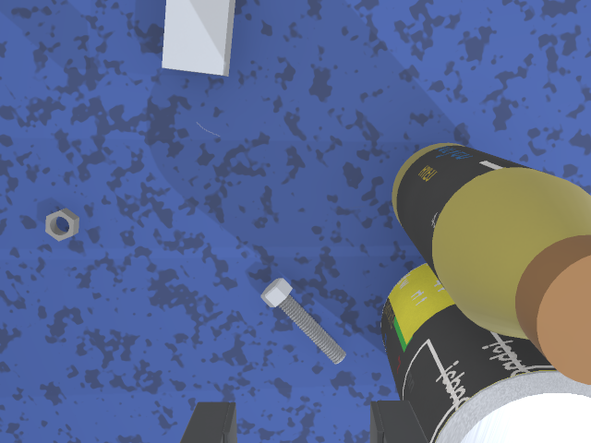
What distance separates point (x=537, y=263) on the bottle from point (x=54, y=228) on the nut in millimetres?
approximately 221 mm
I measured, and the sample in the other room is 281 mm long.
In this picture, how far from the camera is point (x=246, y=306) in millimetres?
approximately 281 mm
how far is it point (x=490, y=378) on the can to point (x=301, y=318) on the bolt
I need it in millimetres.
approximately 121 mm
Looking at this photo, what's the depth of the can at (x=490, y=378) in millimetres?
approximately 163 mm
